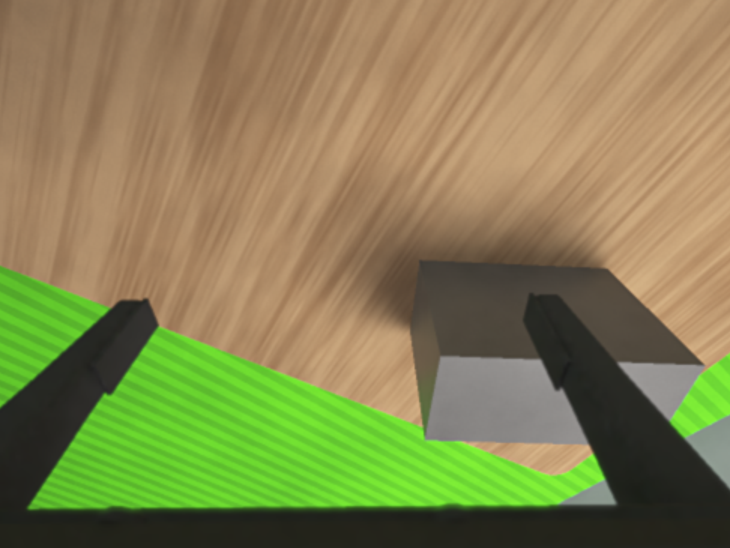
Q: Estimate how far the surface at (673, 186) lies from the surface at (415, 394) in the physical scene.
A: About 7.7 inches.
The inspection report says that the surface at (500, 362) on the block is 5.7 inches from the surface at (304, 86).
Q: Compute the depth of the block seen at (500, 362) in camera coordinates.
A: About 6.2 inches.
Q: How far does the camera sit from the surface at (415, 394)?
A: About 10.9 inches.
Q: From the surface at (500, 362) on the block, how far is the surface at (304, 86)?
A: 5.7 inches.
